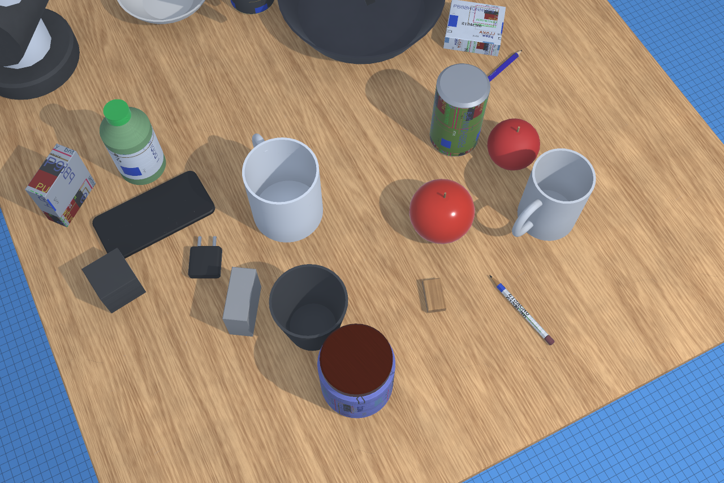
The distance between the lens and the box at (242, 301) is 0.94 m.
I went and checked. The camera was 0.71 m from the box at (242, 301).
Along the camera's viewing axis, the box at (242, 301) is 0.71 m out.
